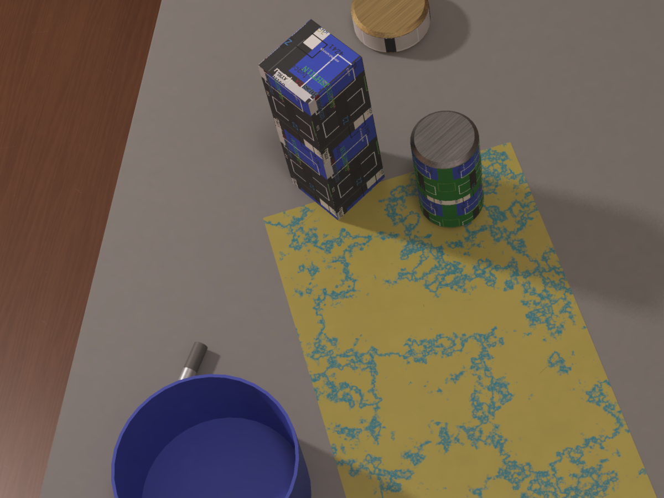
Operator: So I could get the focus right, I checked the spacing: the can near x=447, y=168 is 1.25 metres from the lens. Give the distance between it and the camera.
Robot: 1.25 metres
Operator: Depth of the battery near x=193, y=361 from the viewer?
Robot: 1.3 metres
